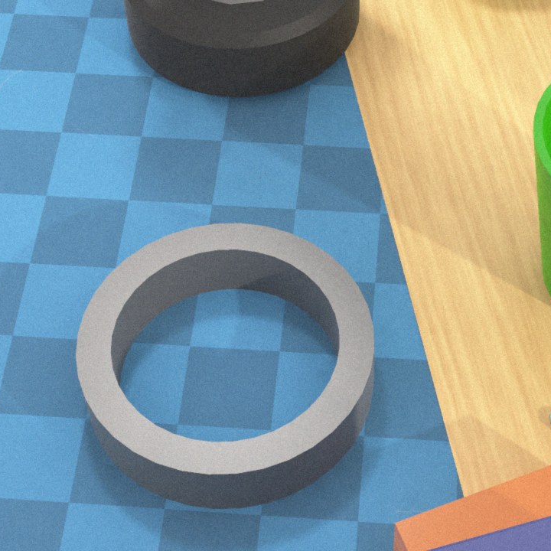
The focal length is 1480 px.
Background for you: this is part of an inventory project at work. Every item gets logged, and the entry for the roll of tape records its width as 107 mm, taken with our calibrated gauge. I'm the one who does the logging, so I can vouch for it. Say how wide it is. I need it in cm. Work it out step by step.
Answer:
Physical span ~ 10.7 cm (as stated)
So the width is 10.7 cm.
